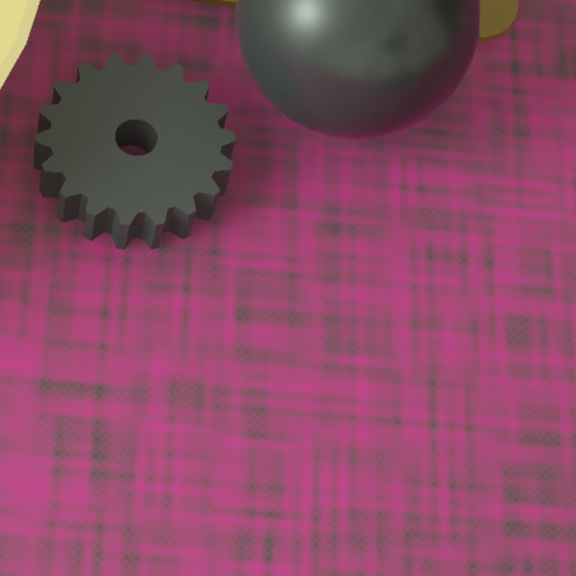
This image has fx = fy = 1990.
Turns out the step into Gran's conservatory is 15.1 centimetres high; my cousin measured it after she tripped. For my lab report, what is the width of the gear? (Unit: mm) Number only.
54

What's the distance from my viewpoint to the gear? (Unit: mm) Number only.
537

